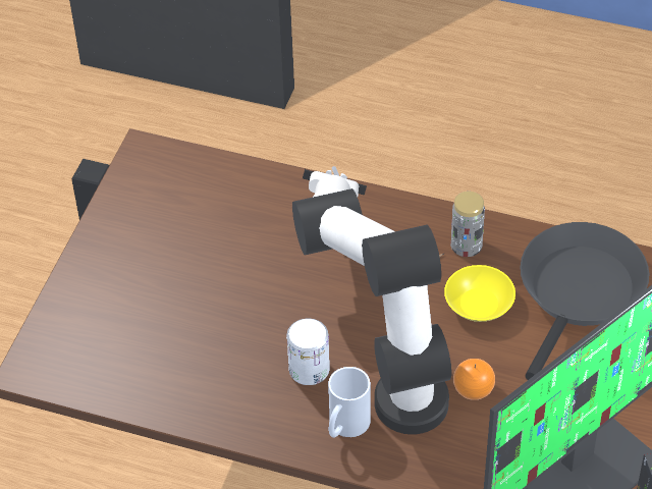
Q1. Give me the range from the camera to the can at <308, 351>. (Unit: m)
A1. About 3.19 m from the camera.

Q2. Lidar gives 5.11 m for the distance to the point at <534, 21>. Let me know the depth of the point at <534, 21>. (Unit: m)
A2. 5.11 m from the camera.

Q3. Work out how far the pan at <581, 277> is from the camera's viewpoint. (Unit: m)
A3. 3.41 m from the camera.

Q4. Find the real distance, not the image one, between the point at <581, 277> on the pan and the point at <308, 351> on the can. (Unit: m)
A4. I get 0.58 m.

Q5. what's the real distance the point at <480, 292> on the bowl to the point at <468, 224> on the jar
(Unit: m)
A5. I get 0.13 m.

